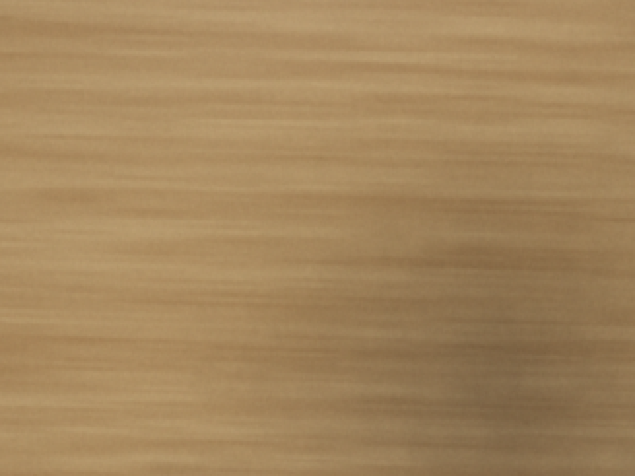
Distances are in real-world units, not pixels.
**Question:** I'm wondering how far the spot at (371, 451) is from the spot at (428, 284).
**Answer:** approx. 2.6cm

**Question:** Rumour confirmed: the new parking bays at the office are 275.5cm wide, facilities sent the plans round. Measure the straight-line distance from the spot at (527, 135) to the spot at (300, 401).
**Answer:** approx. 4.7cm

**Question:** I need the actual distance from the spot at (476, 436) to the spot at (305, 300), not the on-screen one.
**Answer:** approx. 3cm

